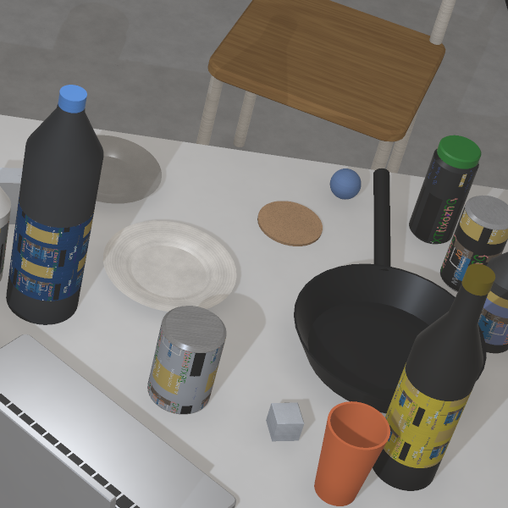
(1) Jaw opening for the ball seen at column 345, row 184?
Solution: 0.04 meters.
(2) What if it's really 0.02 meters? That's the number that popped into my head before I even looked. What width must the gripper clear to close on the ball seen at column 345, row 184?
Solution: 0.04 meters.
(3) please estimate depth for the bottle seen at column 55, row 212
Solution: 1.69 meters.
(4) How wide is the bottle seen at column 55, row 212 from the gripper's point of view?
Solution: 0.09 meters.
